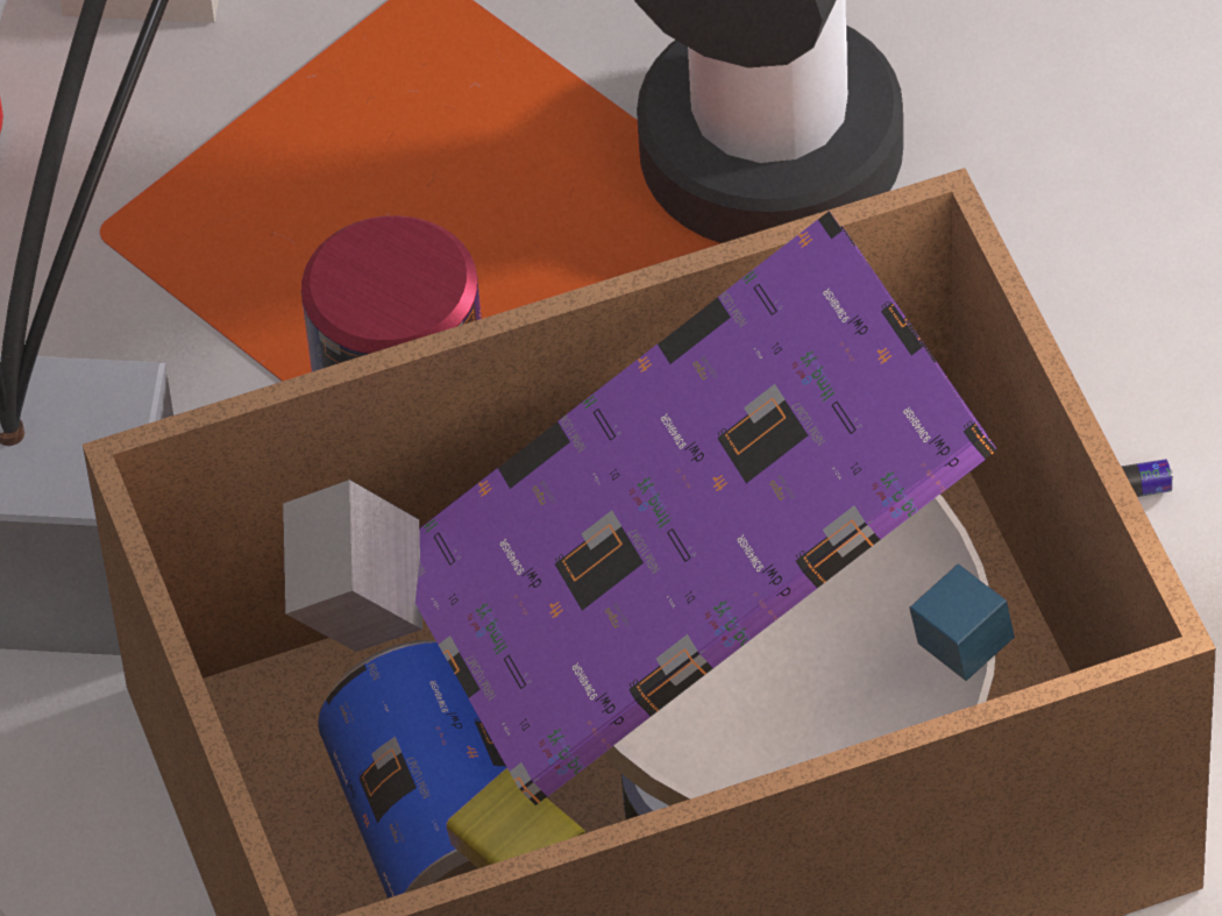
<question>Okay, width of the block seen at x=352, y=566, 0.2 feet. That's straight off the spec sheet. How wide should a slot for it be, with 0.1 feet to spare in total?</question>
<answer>0.3 feet</answer>
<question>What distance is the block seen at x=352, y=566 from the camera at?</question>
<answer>9.3 feet</answer>
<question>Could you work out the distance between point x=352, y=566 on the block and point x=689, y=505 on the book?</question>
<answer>0.5 feet</answer>
